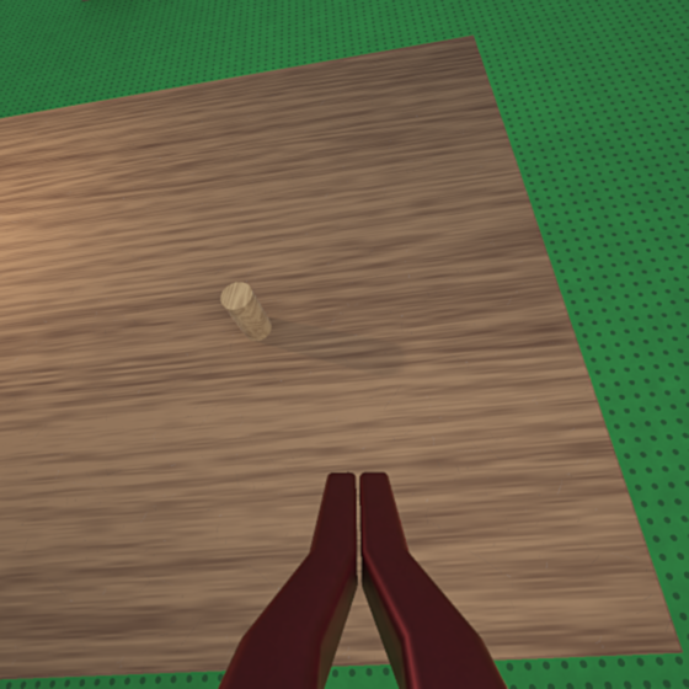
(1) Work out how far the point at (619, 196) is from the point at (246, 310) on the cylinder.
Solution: 145 centimetres
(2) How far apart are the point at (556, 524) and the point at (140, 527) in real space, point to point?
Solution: 36 centimetres
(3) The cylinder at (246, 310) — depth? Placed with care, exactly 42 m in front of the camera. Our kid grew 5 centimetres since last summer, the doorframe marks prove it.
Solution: I think there's been a mix-up: it looks like 42 centimetres, not 42 m.
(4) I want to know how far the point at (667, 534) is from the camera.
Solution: 96 centimetres
